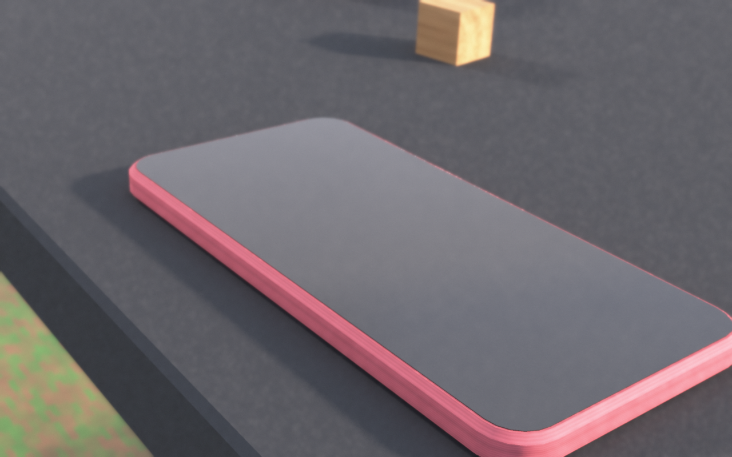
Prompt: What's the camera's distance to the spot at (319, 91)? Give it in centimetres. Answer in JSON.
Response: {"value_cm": 37}

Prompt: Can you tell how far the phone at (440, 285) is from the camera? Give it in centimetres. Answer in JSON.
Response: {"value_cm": 23}

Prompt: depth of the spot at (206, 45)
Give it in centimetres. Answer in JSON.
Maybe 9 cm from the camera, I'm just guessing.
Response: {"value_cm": 41}

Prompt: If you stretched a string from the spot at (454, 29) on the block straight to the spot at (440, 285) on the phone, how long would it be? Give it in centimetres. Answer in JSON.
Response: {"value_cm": 19}

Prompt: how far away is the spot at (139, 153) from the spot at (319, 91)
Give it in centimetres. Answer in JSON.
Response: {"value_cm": 8}

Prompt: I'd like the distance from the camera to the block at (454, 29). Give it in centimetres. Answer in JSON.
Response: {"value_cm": 40}

